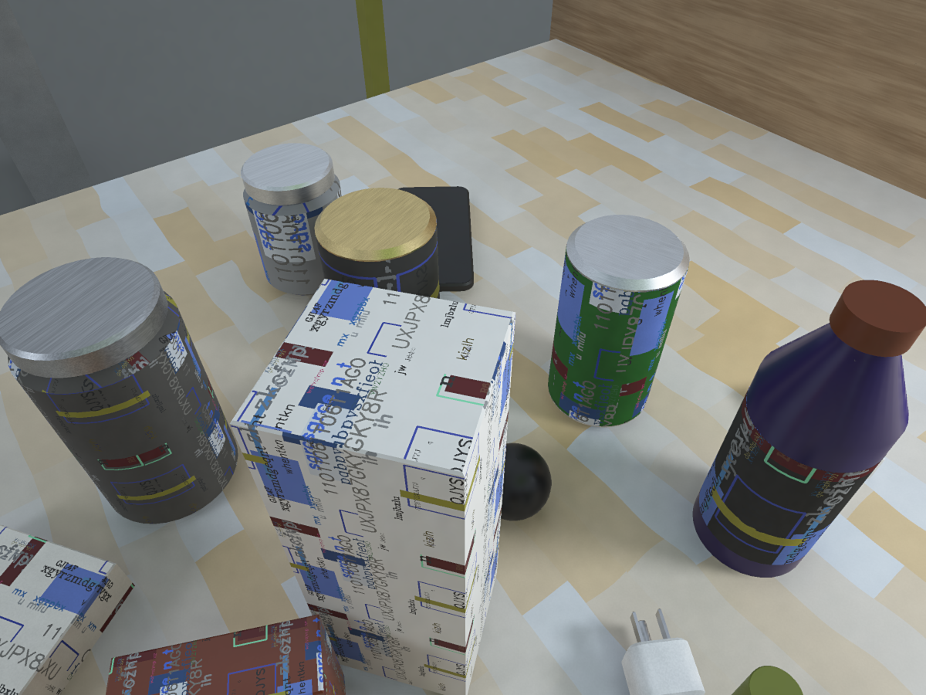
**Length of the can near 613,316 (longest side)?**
Approx. 131 mm

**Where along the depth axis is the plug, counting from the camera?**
Approx. 288 mm

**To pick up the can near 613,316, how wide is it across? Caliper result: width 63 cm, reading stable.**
It looks closer to 63 mm, so I'd double-check that 63 cm.

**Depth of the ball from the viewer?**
Approx. 340 mm

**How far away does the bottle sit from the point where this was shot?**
Approx. 264 mm

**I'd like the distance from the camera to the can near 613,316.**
Approx. 342 mm

